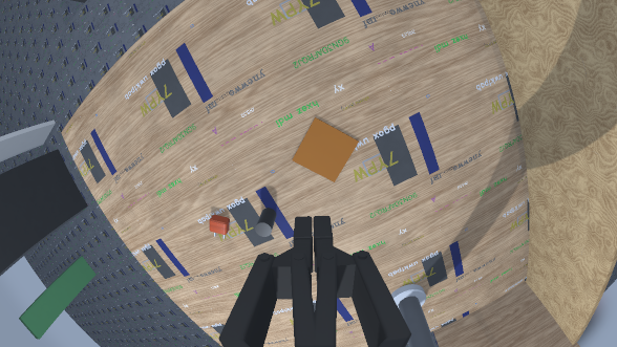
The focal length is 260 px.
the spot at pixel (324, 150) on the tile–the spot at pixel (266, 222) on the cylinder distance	0.152m
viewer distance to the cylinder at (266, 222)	0.409m
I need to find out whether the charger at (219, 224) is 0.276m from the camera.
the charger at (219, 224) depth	0.447m
